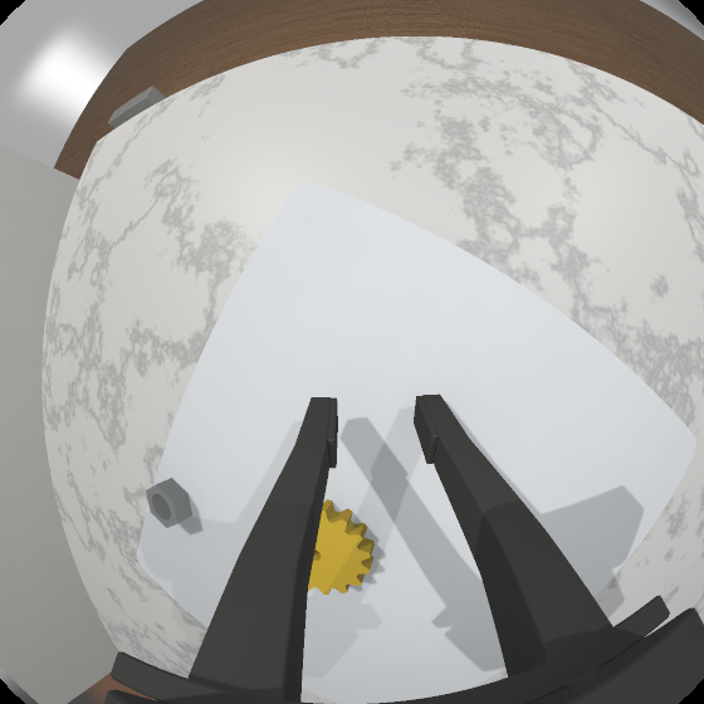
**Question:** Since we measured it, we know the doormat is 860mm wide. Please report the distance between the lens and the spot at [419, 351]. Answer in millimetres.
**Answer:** around 116mm

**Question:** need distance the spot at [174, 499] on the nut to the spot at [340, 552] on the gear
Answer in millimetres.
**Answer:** around 96mm

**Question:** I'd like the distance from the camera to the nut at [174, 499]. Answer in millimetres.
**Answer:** around 131mm

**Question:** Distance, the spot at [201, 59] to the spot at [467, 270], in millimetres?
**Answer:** around 2753mm

